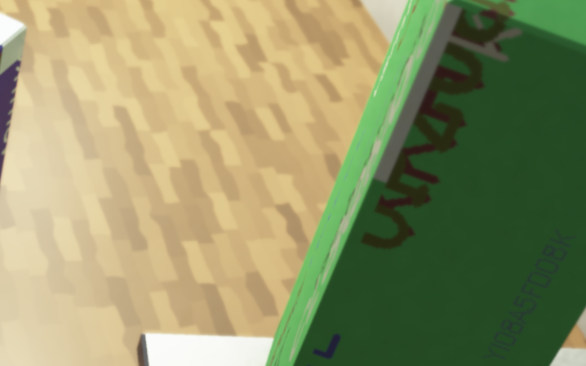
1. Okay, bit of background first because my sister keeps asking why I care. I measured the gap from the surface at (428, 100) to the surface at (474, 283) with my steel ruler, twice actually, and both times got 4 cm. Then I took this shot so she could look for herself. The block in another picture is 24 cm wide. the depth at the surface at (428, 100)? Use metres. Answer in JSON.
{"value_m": 0.193}
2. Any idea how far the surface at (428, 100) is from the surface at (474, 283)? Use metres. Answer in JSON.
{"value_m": 0.04}
